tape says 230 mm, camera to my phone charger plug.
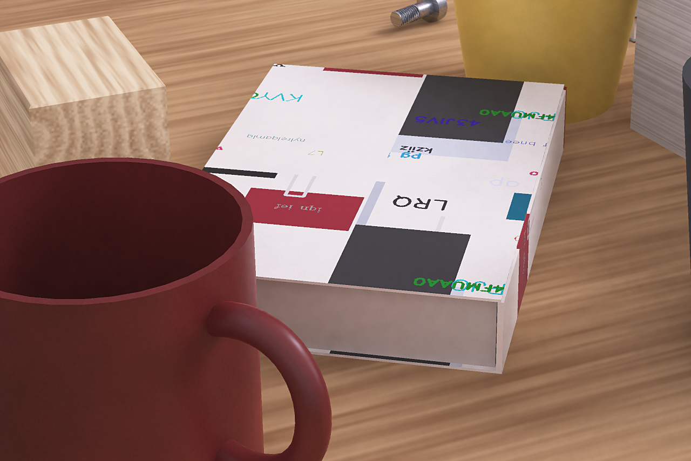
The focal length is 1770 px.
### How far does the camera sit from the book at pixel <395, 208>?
roughly 626 mm

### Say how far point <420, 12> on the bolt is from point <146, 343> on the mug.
roughly 414 mm

